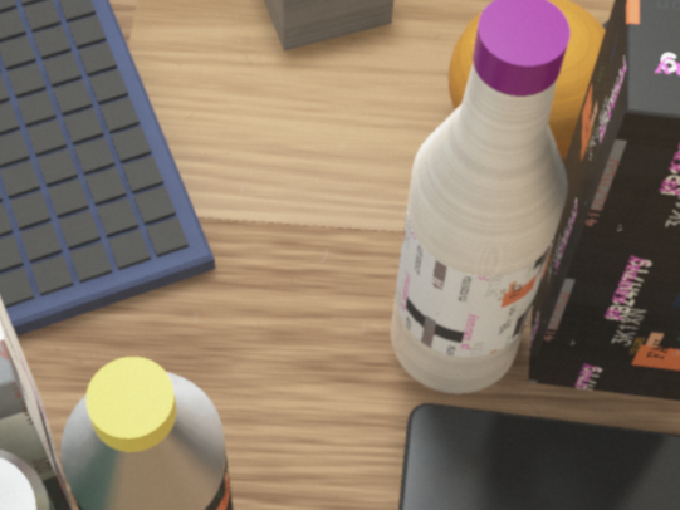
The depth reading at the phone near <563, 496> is 60.3 cm.
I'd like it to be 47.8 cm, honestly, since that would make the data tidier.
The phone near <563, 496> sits 60.3 cm from the camera.
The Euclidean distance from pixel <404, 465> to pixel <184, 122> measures 21.6 cm.
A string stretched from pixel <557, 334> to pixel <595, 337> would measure 1.6 cm.
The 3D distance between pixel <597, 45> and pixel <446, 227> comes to 17.8 cm.
